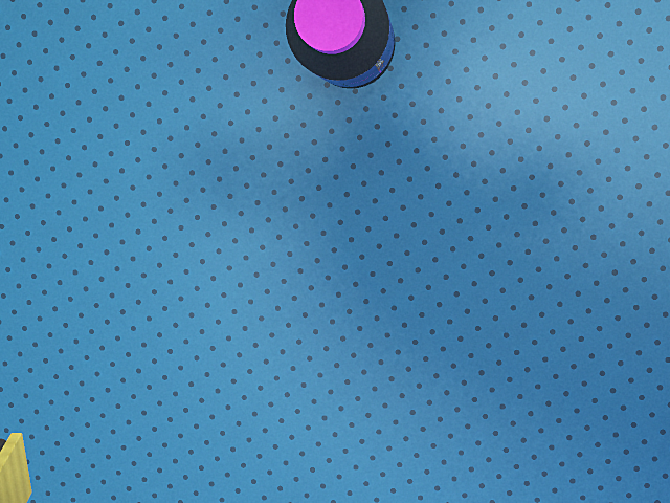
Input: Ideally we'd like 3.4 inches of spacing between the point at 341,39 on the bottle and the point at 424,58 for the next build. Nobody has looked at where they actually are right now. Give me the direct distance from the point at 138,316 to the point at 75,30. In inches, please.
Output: 6.6 inches
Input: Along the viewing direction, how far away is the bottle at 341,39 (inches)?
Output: 14.8 inches
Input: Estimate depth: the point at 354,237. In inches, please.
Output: 19.5 inches
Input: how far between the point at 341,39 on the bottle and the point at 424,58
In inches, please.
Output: 4.5 inches
